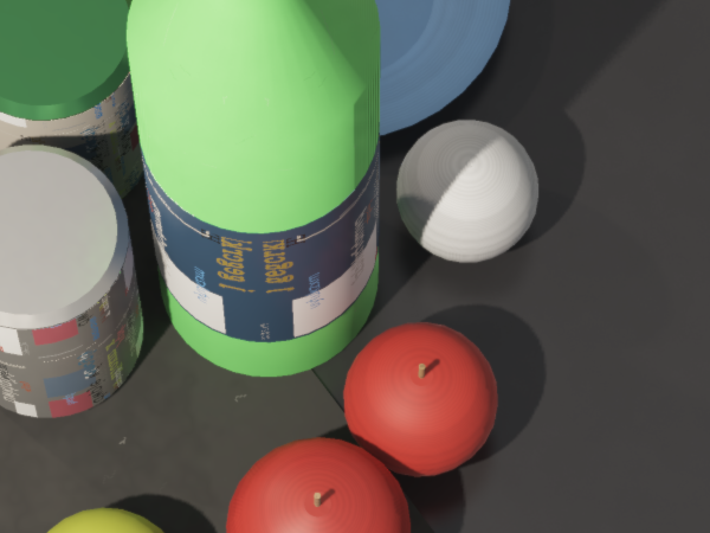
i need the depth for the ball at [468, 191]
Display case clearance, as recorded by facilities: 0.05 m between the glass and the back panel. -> The depth is 1.53 m.
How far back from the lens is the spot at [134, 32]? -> I'd say 1.35 m.
